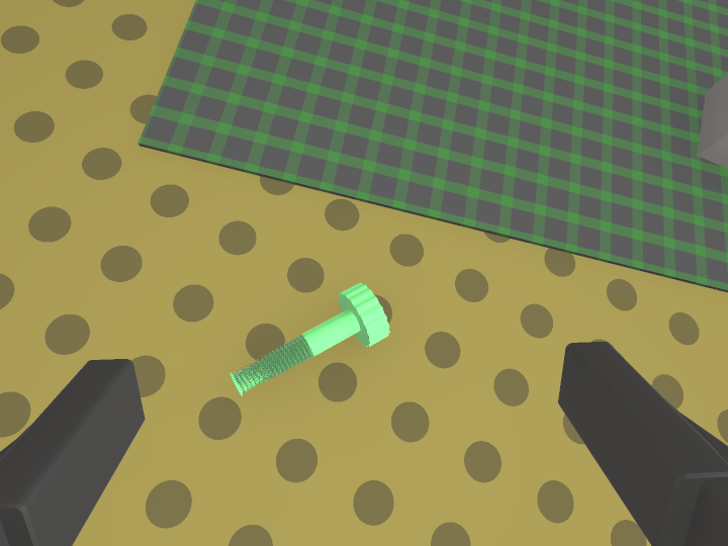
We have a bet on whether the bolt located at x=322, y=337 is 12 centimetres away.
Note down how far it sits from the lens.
Relative to the camera, the bolt located at x=322, y=337 sits at a depth of 15.3 centimetres.

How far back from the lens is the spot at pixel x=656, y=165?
The camera sees the spot at pixel x=656, y=165 at a depth of 21.1 centimetres.

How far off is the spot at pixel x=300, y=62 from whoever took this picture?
The range from the camera to the spot at pixel x=300, y=62 is 19.8 centimetres.

